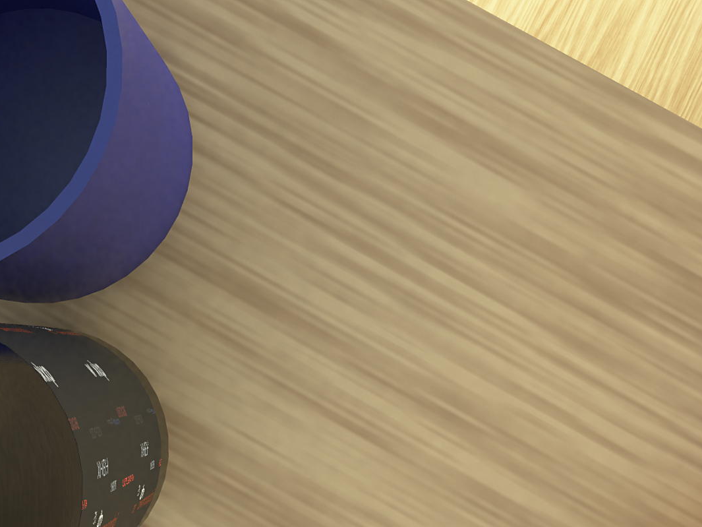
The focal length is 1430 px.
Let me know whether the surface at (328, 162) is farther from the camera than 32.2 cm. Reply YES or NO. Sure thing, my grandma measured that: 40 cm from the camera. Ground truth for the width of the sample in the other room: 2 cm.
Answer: YES.
